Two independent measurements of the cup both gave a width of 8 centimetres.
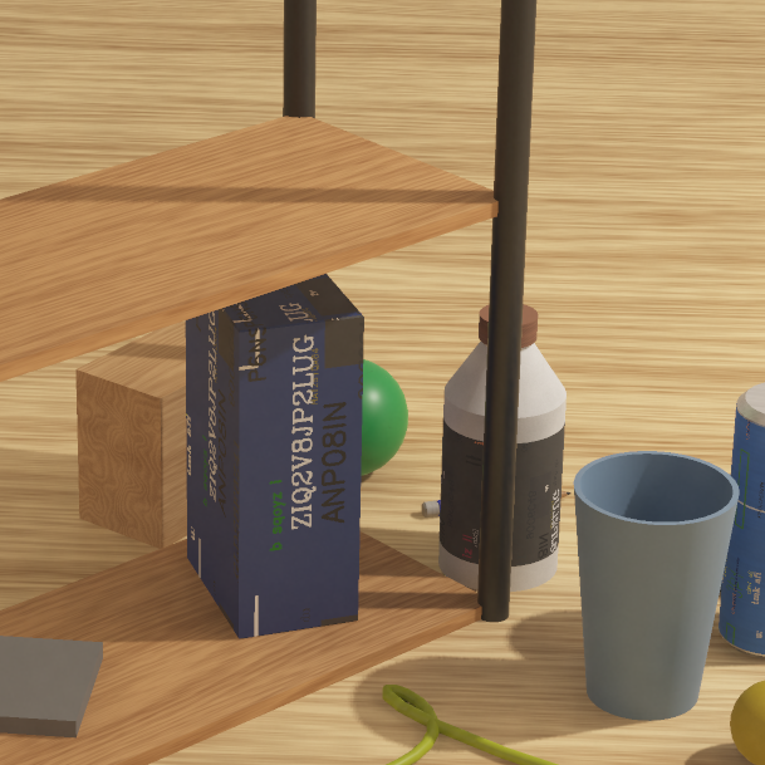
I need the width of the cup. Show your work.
Actual size ≈ 8.0 cm, as given
So the width is 8.0 cm.
